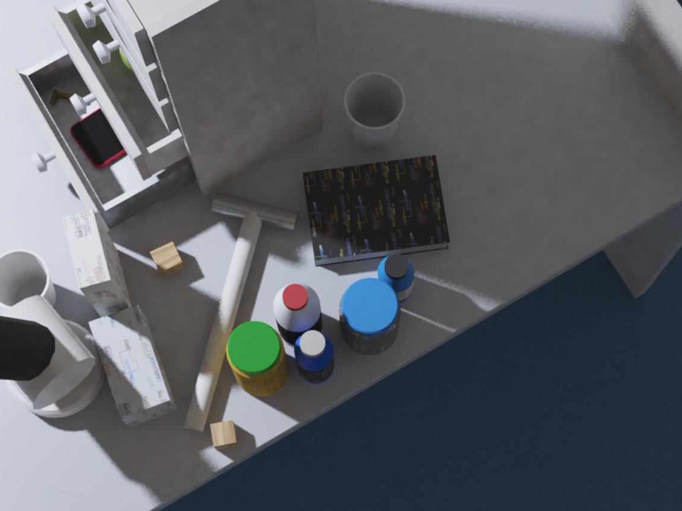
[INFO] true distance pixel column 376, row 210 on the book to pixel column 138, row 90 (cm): 34
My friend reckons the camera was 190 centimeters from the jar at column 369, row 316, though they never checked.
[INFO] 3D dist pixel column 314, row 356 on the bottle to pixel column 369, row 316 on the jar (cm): 8
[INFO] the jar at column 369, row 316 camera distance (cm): 175
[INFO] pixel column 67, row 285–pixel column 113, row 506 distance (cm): 29
